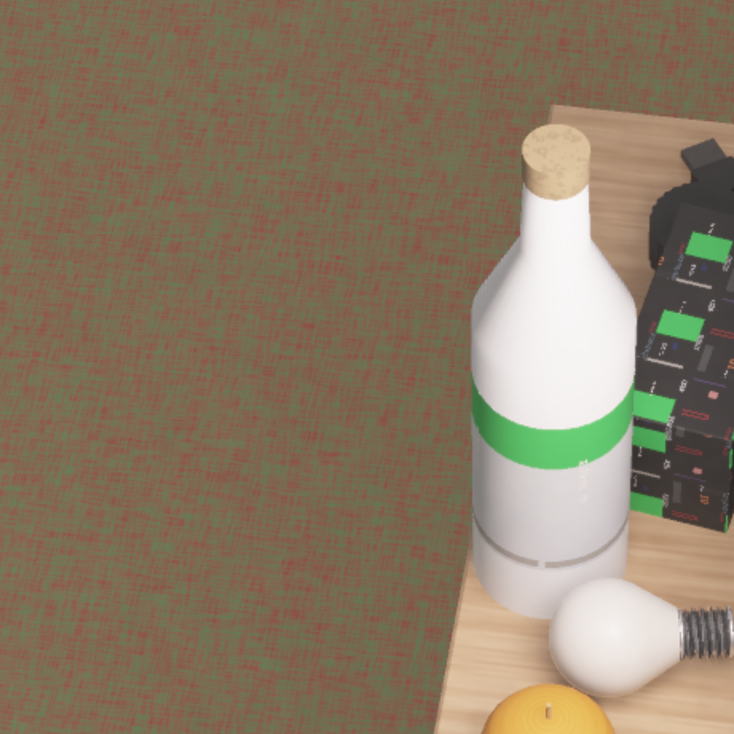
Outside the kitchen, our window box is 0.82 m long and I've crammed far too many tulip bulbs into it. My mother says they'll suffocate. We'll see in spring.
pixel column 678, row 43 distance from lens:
3.67 m
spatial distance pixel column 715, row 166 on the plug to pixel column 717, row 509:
0.23 m
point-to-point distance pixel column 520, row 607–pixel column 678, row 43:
1.57 m
